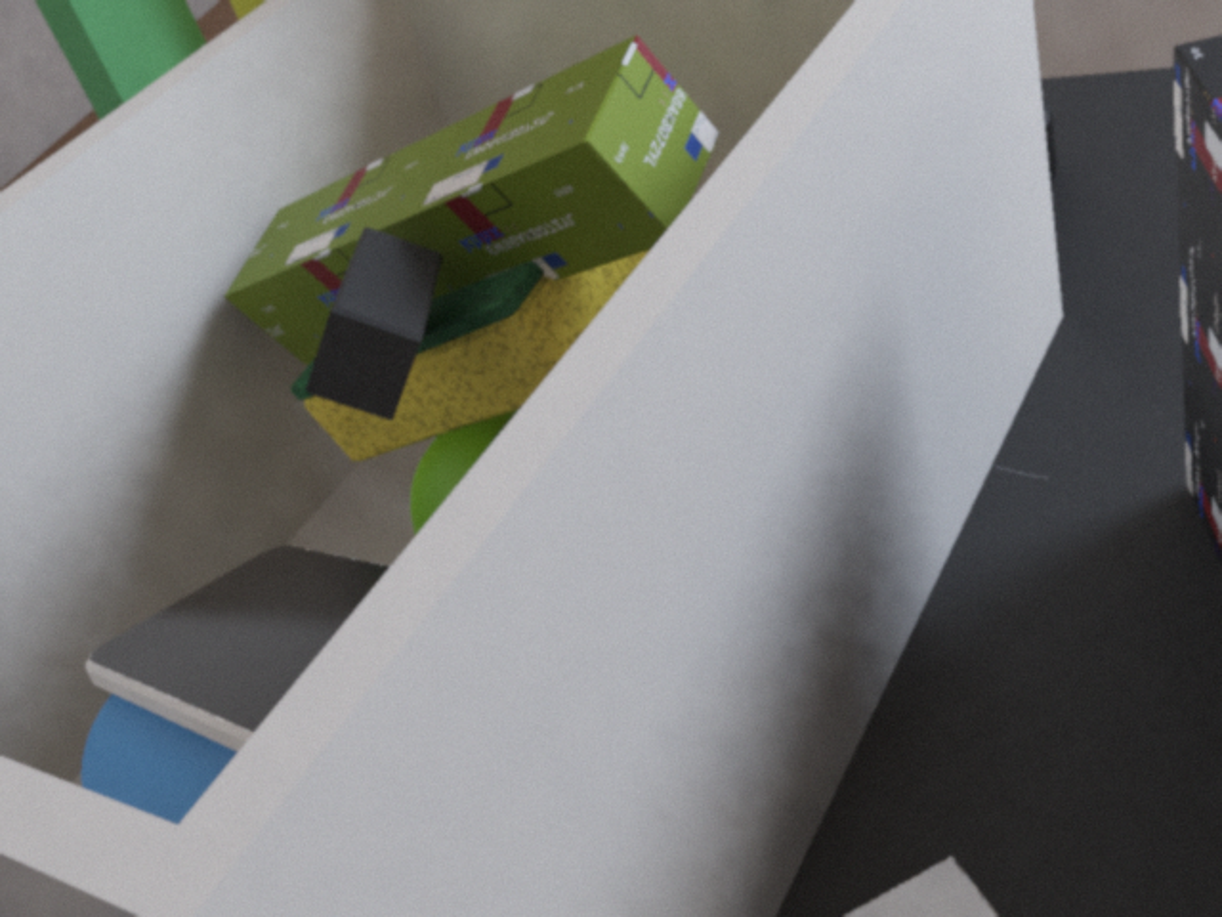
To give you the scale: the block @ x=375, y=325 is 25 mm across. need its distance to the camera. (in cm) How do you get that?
Actual size = 2.5 cm, as given
Edge pixels: (331, 308), (421, 338)
Apparent size = √((421 − 331)² + (338 − 308)²) = 95 px
Focal length ≈ 1390 px
Distance from the camera = focal length × actual size ÷ apparent size = 1390 × 2.5 ÷ 95 = 36.6 cm
